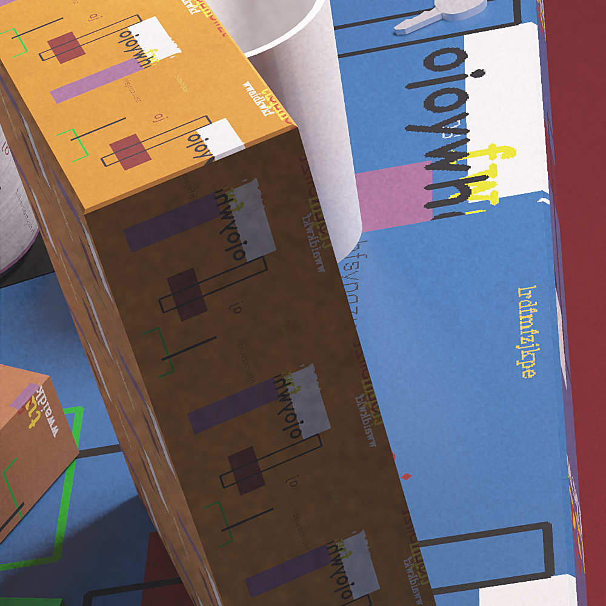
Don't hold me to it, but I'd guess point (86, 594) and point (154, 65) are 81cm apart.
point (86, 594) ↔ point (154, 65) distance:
23cm
